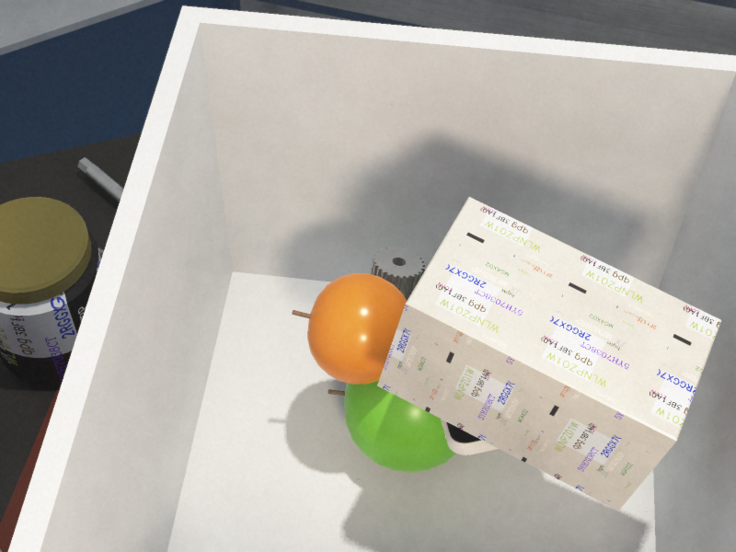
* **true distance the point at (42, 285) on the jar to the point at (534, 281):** 29 centimeters
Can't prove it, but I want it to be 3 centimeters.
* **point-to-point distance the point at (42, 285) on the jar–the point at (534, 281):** 29 centimeters
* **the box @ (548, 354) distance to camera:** 51 centimeters
